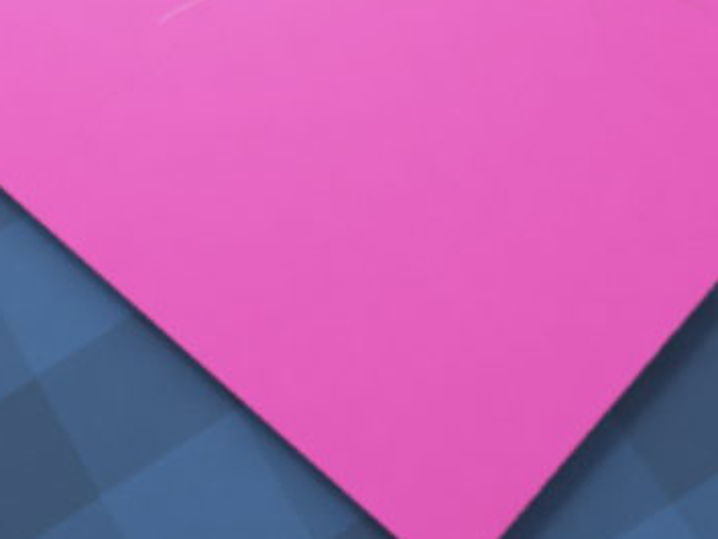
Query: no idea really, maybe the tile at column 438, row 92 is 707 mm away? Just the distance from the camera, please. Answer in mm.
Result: 185 mm, roughly.
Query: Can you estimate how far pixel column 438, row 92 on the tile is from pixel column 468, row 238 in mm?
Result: The distance is about 21 mm.
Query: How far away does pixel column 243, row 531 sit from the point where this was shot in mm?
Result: 176 mm.
